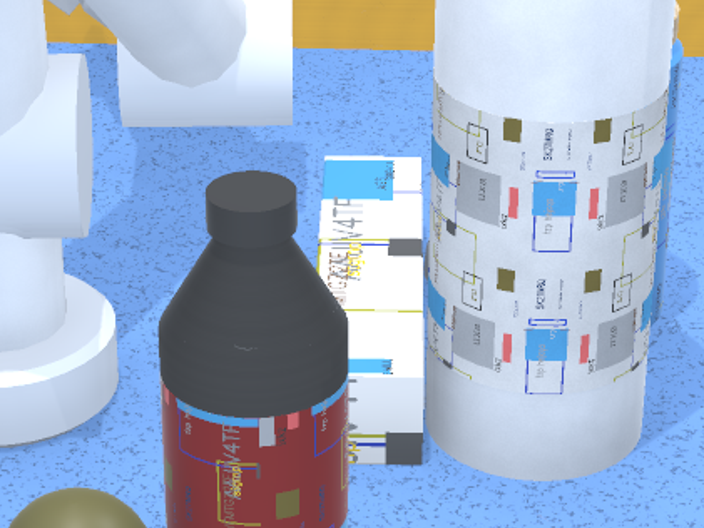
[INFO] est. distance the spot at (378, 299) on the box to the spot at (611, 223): 13 cm
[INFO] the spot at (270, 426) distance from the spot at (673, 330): 30 cm
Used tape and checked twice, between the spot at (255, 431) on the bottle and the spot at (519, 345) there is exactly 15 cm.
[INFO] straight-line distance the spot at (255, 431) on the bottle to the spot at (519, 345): 15 cm
